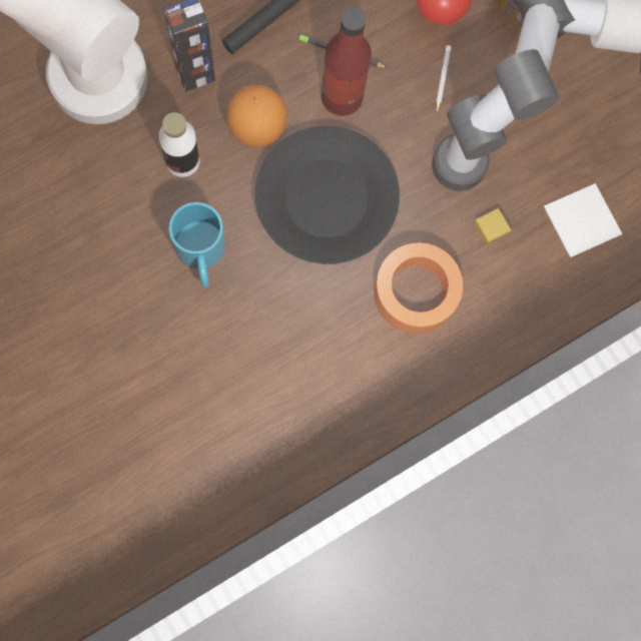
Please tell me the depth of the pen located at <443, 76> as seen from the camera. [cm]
157 centimetres

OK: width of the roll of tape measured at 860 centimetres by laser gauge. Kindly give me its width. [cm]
Roughly 11 centimetres. The 860 centimetres figure must have the wrong number or unit.

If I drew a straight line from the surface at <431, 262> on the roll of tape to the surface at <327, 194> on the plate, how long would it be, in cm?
18 centimetres

